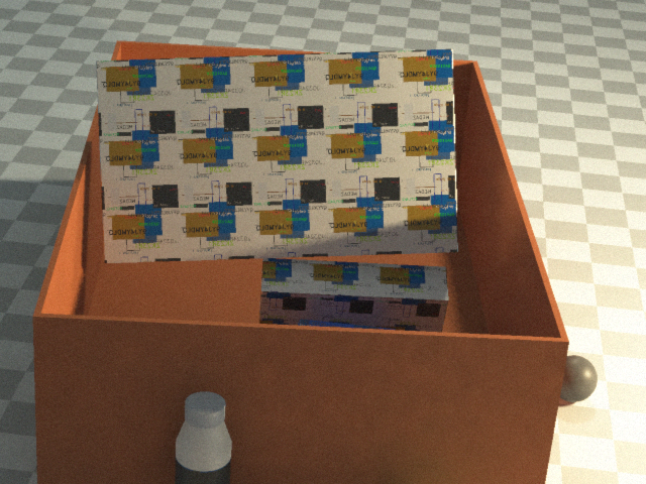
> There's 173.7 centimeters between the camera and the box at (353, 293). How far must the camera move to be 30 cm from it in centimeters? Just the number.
143.7
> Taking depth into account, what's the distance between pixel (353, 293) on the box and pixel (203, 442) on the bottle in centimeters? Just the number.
36.1
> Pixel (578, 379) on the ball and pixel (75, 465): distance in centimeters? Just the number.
61.1
